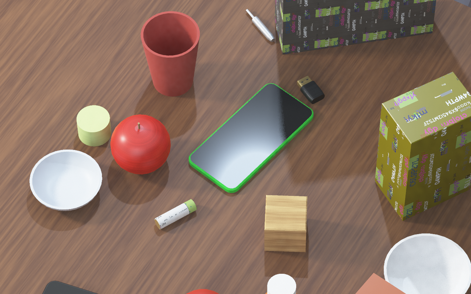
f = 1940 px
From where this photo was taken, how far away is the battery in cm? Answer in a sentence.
The battery sits 225 cm from the camera.

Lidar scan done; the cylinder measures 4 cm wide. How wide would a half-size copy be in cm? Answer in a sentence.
That would be 2 cm.

